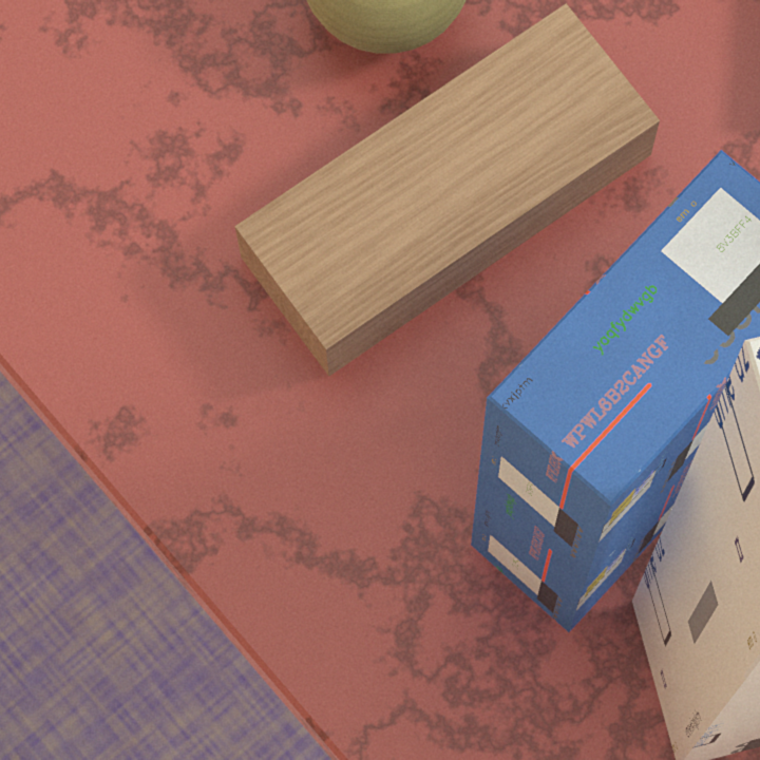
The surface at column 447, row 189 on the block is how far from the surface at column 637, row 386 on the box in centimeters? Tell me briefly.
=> About 18.6 centimeters apart.
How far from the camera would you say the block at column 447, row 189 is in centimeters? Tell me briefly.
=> Approximately 82.3 centimeters.
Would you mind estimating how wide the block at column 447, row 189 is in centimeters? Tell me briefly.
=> Approximately 5.6 centimeters.
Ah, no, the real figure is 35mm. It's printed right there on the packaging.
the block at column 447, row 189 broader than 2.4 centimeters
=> yes
